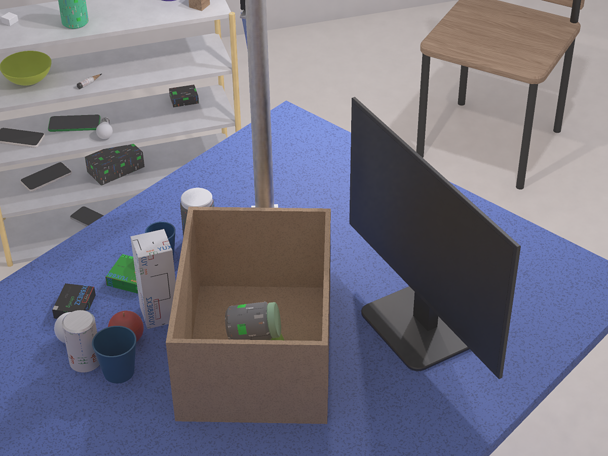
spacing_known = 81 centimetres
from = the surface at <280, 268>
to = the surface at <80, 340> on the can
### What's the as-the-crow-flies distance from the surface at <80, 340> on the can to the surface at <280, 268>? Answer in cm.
81 centimetres

